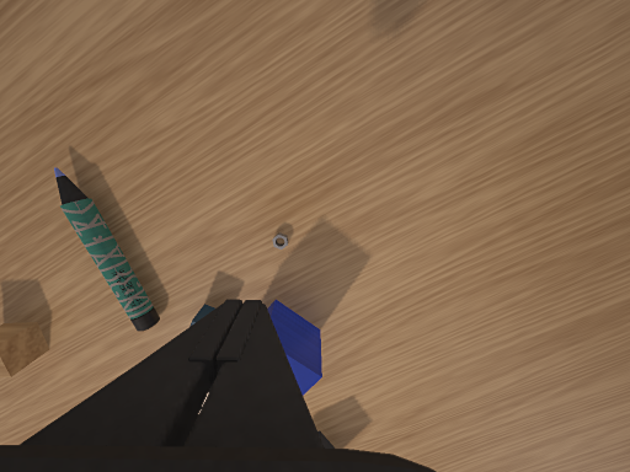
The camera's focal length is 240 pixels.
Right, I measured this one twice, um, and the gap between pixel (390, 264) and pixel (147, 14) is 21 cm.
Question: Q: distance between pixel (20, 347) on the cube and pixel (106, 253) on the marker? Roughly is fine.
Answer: ~11 cm

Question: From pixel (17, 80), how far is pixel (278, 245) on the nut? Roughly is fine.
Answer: ~18 cm

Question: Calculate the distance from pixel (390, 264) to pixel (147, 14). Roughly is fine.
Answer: 21 cm

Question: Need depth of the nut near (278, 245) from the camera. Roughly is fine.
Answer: ~17 cm

